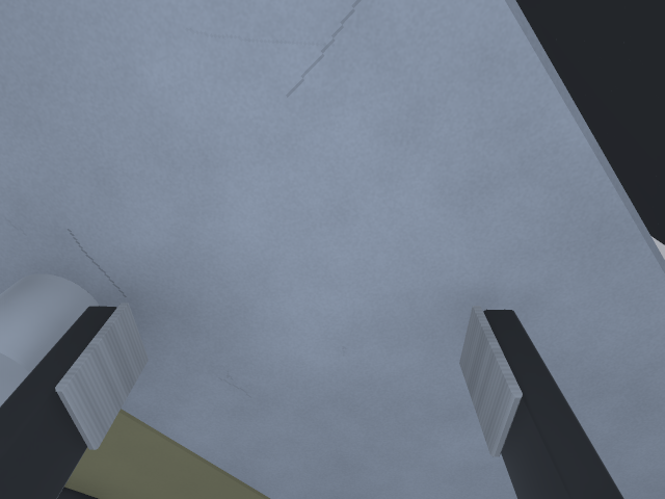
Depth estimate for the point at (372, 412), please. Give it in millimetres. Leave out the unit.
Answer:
121
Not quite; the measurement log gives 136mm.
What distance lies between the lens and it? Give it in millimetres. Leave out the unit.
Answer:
136
